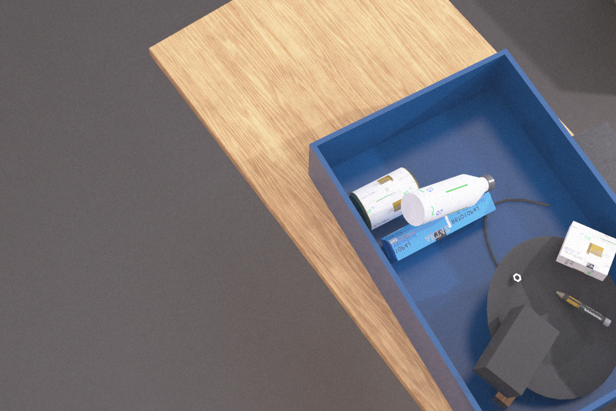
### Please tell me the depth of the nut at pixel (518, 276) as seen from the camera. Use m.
1.59 m

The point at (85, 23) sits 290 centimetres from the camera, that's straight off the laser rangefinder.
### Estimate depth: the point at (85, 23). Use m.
2.9 m

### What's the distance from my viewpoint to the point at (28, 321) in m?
2.52 m

